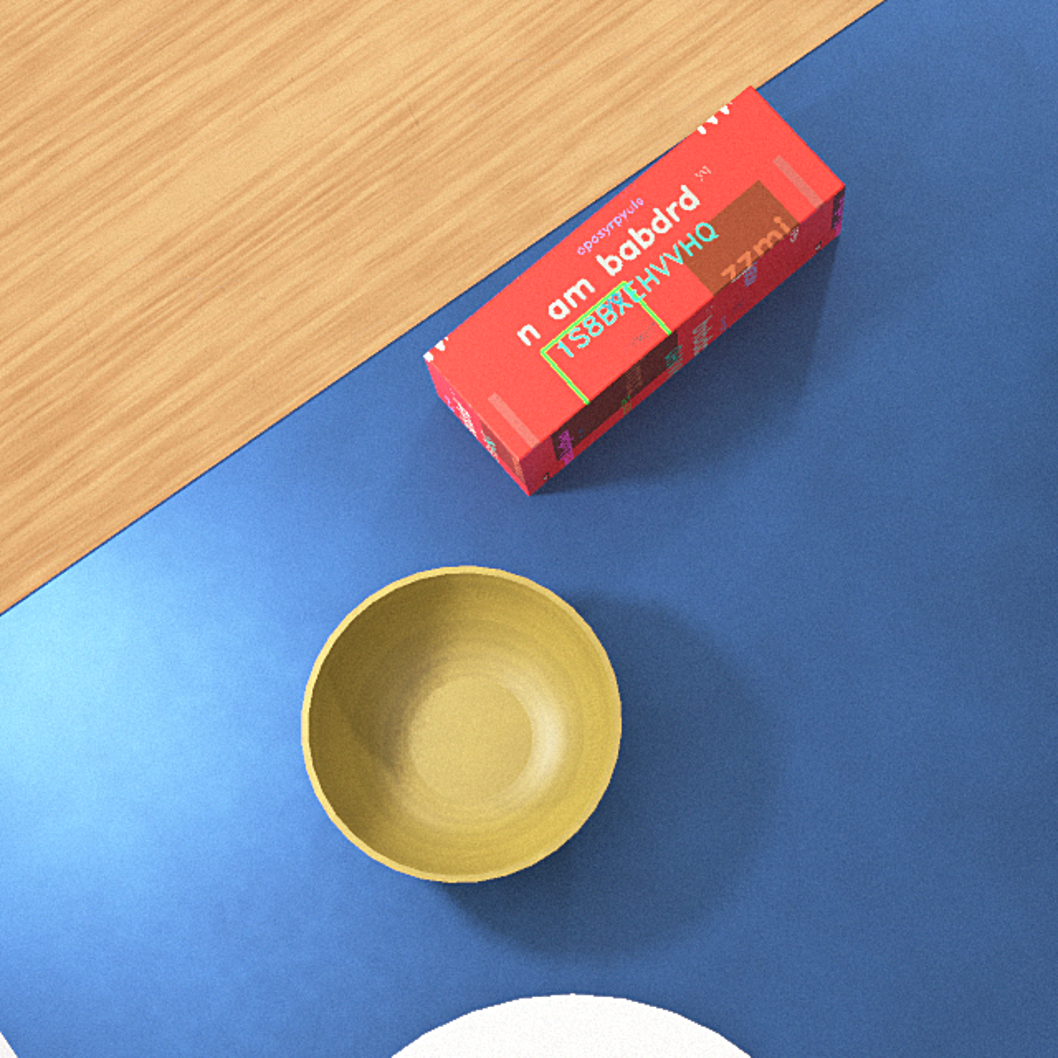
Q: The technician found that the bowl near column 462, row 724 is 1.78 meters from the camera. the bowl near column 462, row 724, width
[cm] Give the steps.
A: Depth ≈ 178.0 cm (given)
Edge pixels: (348, 837), (575, 610)
Apparent span = √((575 − 348)² + (837 − 610)²) = 321 px
Focal length ≈ 2960 px
Real span = depth × apparent span / focal length = 178.0 × 321 / 2960 = 19.3 cm
